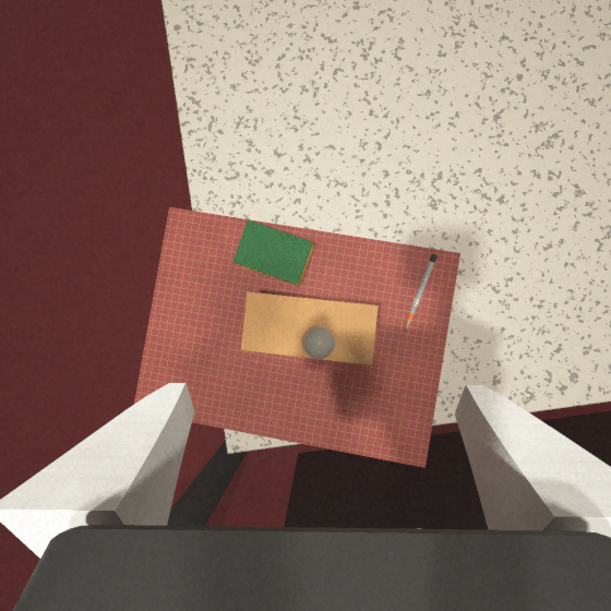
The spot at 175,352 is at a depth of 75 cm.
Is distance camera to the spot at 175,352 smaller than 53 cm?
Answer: no
